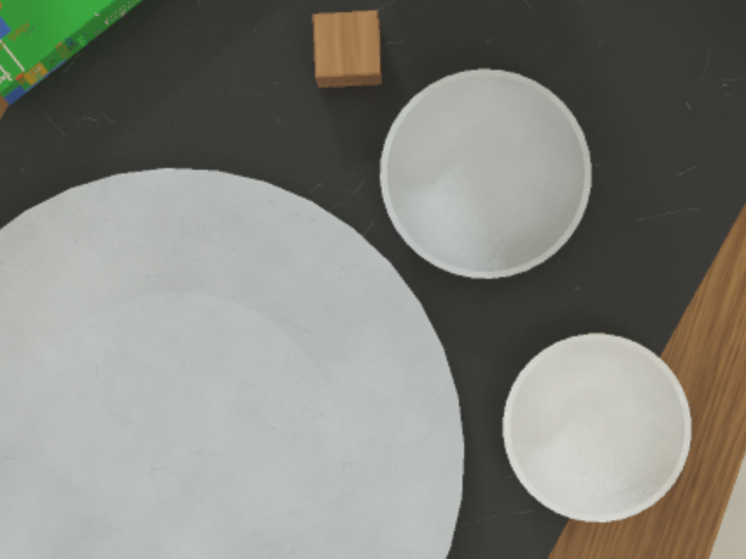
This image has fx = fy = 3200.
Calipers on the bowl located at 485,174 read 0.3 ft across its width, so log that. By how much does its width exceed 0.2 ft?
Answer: 0.1 ft
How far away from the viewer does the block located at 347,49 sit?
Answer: approximately 4.6 ft
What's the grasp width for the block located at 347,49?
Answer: approximately 0.1 ft
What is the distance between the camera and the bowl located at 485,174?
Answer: approximately 4.6 ft
